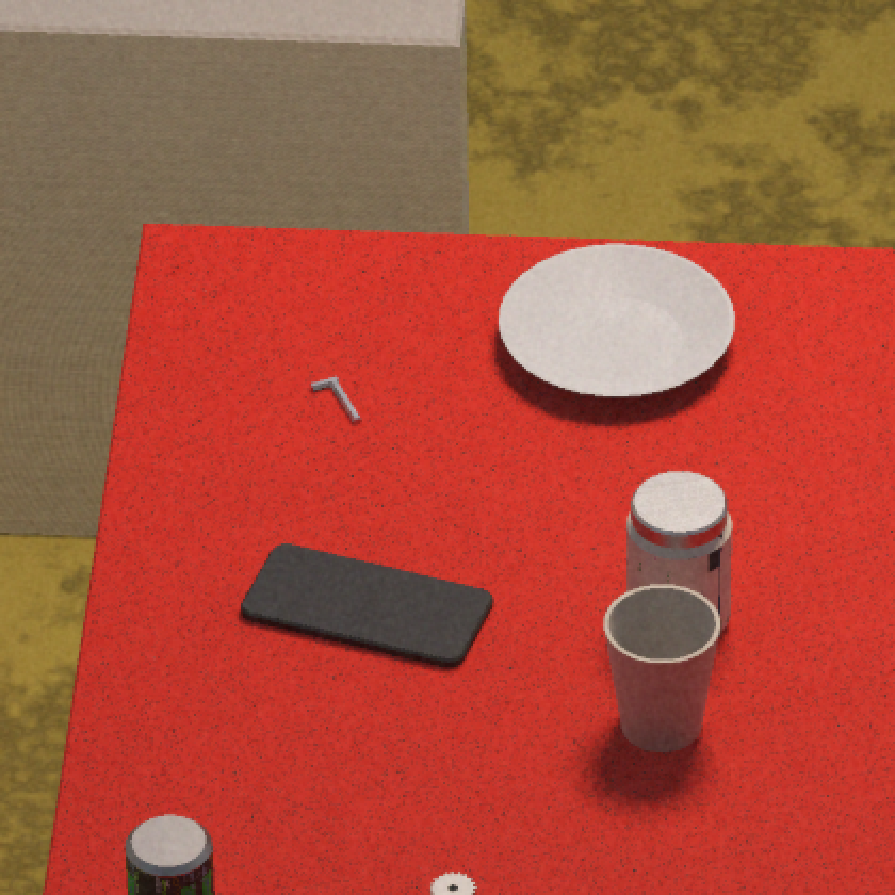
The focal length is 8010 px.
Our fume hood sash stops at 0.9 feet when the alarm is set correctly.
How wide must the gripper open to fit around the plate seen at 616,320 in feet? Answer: approximately 0.5 feet
